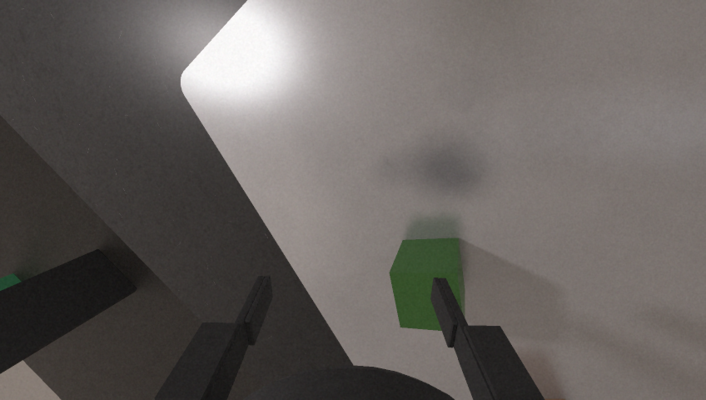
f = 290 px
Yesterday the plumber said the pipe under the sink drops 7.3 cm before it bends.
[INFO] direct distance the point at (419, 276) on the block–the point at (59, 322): 202.1 cm
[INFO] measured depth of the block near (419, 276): 18.8 cm
